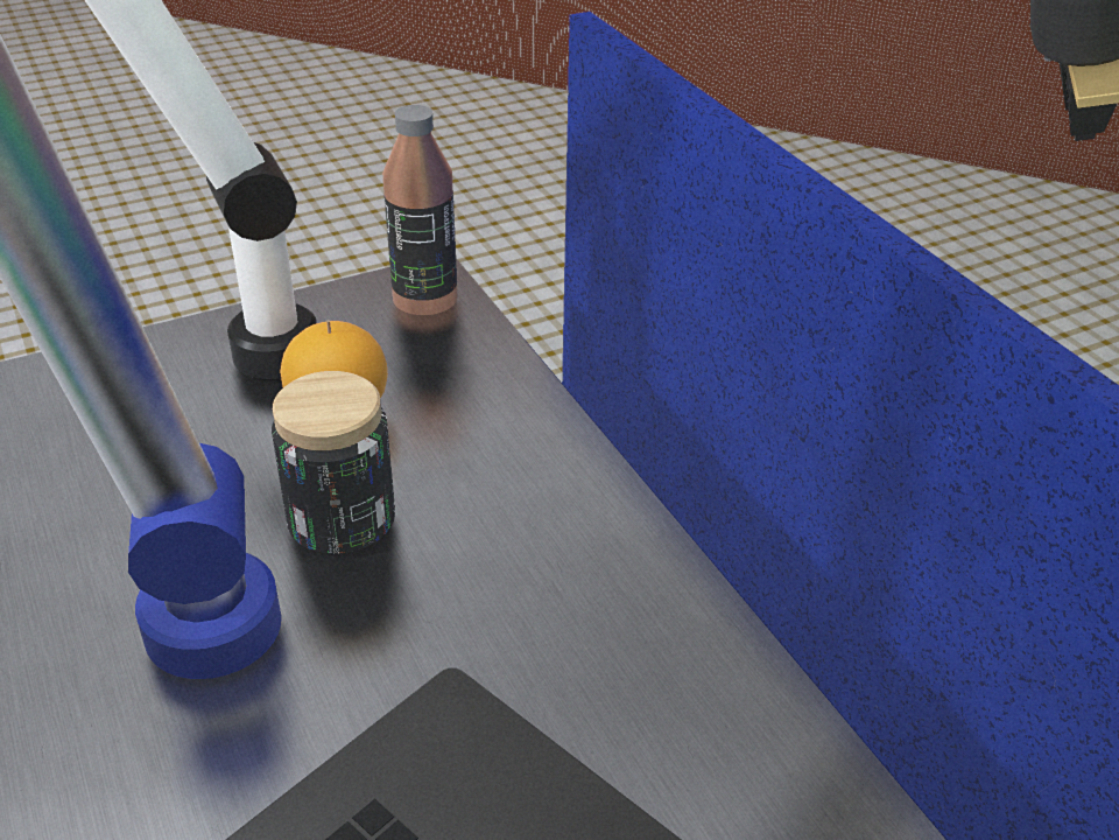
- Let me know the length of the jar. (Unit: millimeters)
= 122
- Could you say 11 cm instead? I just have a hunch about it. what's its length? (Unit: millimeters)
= 122
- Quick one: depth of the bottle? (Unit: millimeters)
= 1008
